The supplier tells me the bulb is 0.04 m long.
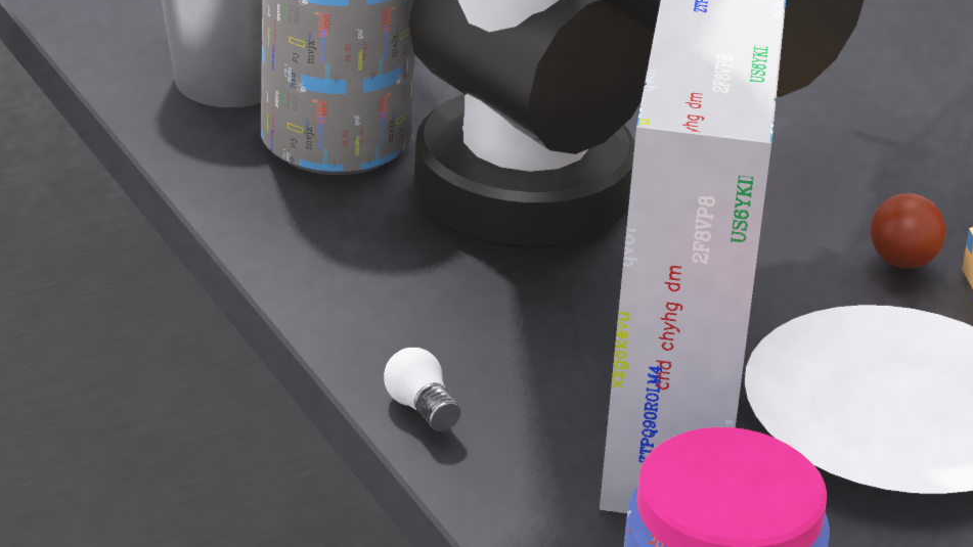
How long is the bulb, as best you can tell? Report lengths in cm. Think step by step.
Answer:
True size = 4.0 cm (as stated)
There's nothing to calculate: the length is 4.0 cm.
